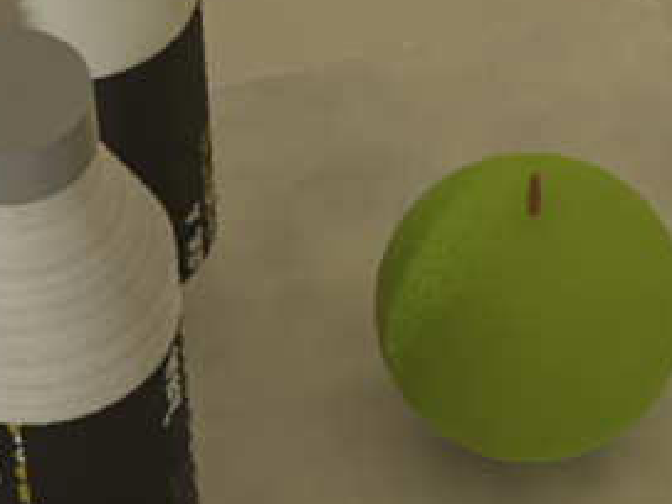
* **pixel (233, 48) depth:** 1.892 m
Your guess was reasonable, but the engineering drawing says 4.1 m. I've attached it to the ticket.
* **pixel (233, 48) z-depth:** 4.1 m
